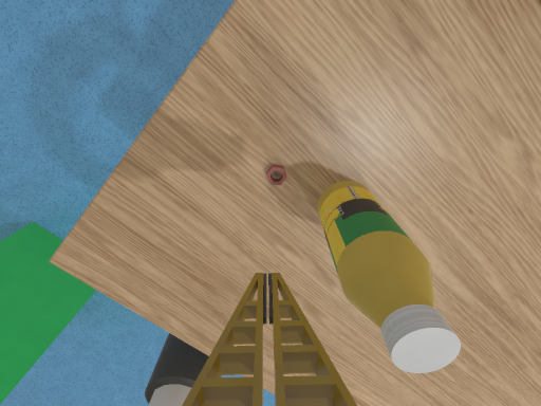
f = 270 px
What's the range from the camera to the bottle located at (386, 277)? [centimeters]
I'd estimate 14.1 cm.
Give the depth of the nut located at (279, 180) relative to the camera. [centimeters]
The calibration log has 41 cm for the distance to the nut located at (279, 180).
No need to estimate: it's 41 cm.
